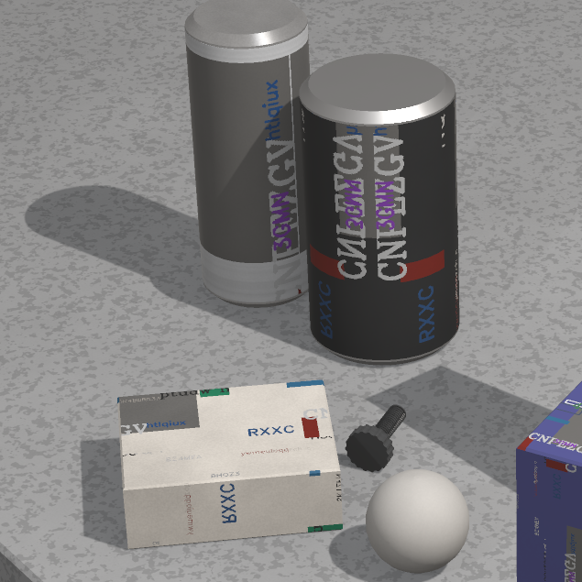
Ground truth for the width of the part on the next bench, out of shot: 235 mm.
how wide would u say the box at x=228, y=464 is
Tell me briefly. 83 mm, roughly.
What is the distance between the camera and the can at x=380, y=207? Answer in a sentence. That's 1136 mm.
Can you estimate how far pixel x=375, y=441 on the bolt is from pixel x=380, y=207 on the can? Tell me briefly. Around 104 mm, point to point.
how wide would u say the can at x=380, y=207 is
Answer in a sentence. That'd be about 64 mm.
